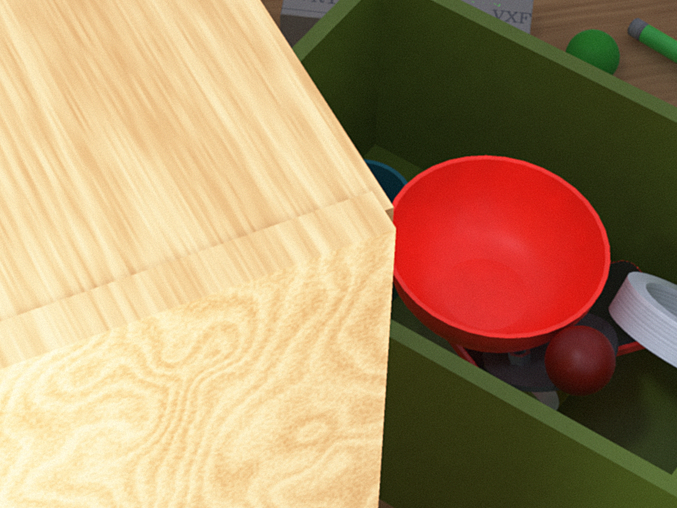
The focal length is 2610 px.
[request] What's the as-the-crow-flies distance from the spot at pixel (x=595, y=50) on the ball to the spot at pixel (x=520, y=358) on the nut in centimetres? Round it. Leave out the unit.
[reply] 34
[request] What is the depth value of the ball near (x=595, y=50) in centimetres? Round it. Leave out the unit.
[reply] 188
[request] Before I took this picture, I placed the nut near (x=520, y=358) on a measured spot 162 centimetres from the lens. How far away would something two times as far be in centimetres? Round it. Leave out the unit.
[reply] 324
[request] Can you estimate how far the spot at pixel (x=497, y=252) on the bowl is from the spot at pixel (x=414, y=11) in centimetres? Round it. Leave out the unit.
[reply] 18
